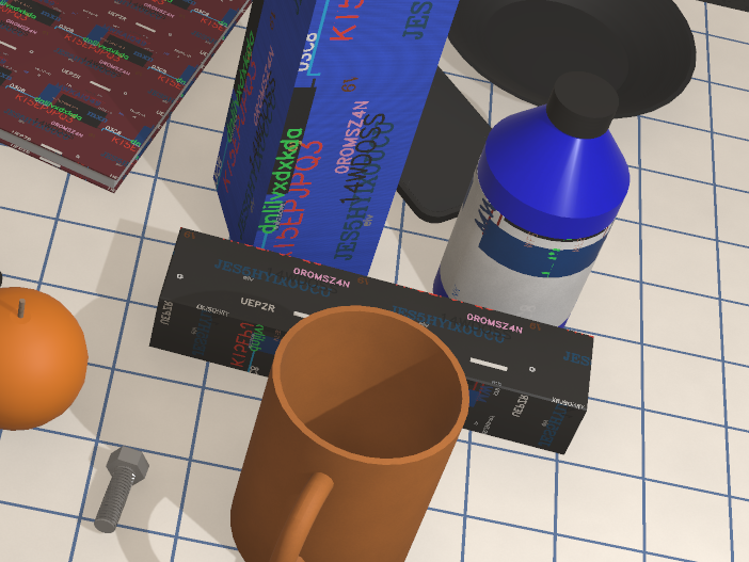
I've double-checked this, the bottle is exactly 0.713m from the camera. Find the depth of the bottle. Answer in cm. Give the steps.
Depth = 71.3 cm, as given
There's nothing to calculate: the depth is 71.3 cm.
